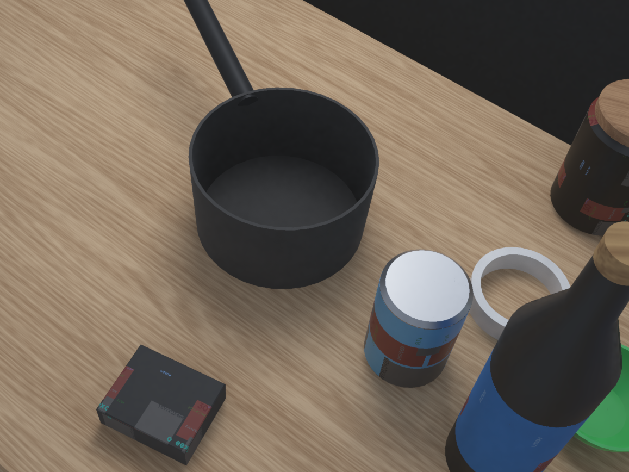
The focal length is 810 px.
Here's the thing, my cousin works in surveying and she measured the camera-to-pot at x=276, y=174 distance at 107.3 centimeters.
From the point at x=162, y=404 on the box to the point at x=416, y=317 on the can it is 27.8 centimeters.
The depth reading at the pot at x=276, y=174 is 107.3 centimeters.
